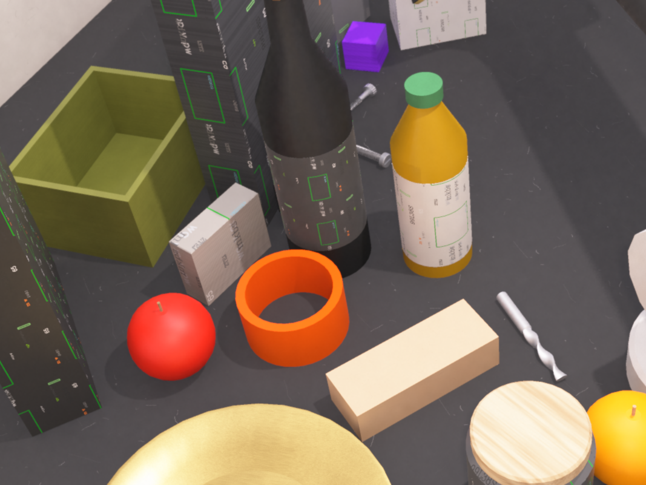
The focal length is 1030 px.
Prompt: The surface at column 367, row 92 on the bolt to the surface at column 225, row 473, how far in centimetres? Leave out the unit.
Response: 47.3

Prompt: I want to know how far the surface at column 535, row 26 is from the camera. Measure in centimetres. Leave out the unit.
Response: 116.7

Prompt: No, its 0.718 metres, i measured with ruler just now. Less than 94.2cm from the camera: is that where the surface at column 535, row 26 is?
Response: Yes.

